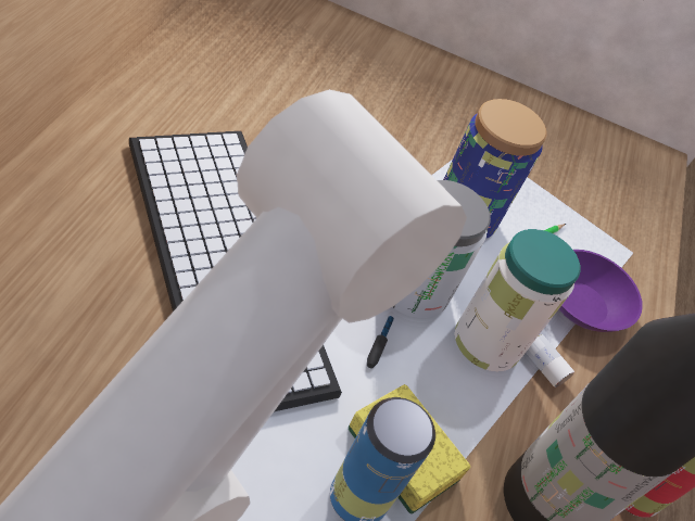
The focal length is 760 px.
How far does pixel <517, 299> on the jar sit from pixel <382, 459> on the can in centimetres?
The 3D distance between pixel <382, 459> on the can and pixel <517, 299> on the jar comes to 21.8 cm.
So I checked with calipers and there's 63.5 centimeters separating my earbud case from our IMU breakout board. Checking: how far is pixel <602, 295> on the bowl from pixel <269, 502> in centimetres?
The Euclidean distance from pixel <602, 295> on the bowl to pixel <269, 502> measures 46.1 cm.
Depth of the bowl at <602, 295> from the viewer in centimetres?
Measured from the camera, the bowl at <602, 295> is 87.6 cm away.
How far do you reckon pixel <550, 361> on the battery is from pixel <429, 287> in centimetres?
The 3D distance between pixel <550, 361> on the battery and pixel <429, 287> comes to 14.9 cm.
